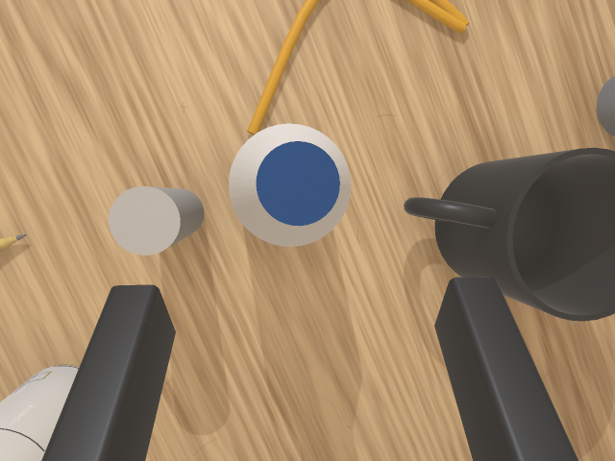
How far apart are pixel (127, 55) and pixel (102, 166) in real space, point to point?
6.8 centimeters
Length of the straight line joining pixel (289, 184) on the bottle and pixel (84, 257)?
17.2 centimeters
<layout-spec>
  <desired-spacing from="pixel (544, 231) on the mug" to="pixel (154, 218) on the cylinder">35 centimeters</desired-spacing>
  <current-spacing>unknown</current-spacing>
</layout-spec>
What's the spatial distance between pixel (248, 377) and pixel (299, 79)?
19.3 centimeters
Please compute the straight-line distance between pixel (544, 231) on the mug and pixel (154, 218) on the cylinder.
24.9 centimeters
